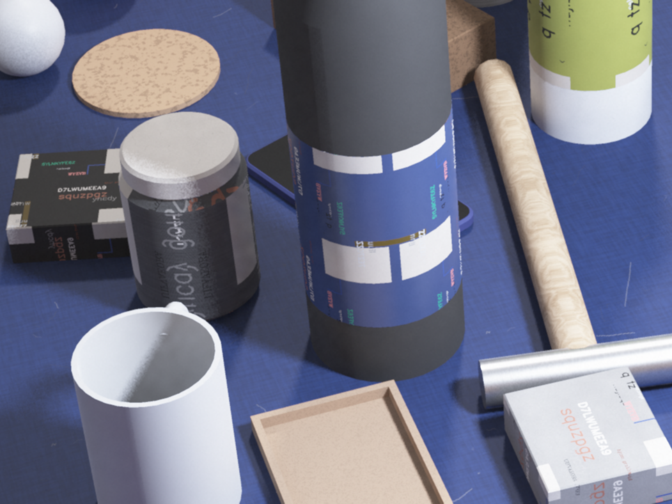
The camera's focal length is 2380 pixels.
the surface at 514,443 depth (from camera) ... 126.3cm
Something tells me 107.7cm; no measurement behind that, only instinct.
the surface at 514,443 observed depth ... 126.3cm
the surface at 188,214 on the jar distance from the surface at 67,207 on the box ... 13.2cm
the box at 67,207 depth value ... 142.3cm
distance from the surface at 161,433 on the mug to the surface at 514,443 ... 19.9cm
